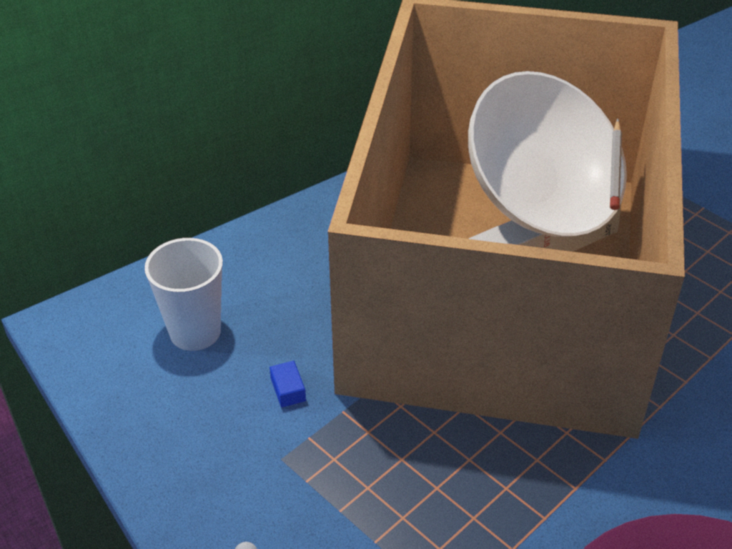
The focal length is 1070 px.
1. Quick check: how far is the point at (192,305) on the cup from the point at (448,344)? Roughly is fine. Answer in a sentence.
My estimate is 10in.
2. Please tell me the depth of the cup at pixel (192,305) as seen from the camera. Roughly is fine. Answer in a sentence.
The cup at pixel (192,305) sits about 42in away.
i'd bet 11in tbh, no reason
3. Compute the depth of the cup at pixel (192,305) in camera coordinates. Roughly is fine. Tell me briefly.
42in or so.
